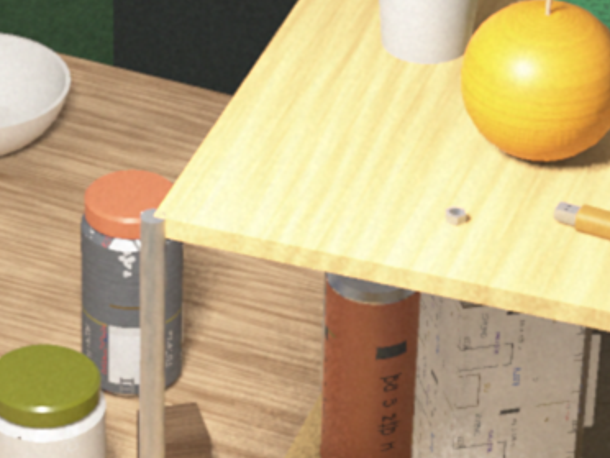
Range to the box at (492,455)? Seen from the camera, the box at (492,455) lies at a depth of 1.93 meters.
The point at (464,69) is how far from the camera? Measured from the camera, the point at (464,69) is 1.8 meters away.
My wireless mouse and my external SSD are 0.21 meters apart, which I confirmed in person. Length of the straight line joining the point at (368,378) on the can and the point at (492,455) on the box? The direct distance between the point at (368,378) on the can and the point at (492,455) on the box works out to 0.13 meters.
